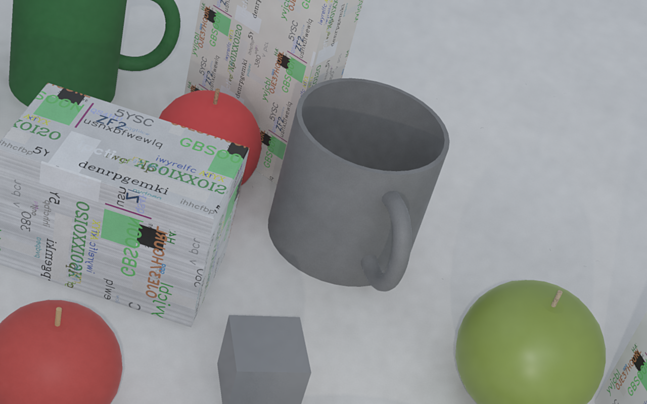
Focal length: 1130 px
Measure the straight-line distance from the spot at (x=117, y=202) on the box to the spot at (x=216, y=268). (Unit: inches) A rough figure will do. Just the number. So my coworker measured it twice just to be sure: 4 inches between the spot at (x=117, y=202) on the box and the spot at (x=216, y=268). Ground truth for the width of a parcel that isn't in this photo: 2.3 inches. 4
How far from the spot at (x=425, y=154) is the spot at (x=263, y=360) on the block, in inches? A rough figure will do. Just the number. 8
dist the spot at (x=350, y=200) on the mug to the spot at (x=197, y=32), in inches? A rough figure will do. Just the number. 7
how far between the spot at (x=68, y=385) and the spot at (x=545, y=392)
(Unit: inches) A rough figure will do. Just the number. 10
